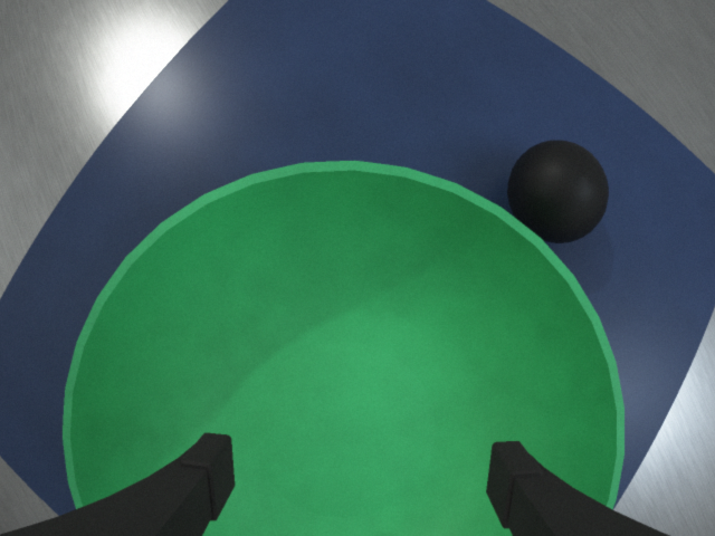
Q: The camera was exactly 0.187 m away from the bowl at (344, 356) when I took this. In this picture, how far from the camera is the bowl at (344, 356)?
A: 0.187 m
